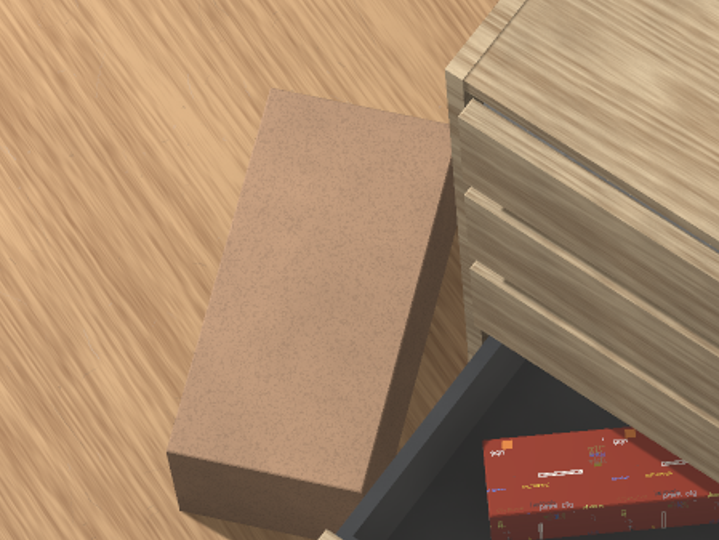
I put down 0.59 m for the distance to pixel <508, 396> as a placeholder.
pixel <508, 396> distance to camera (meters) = 2.63
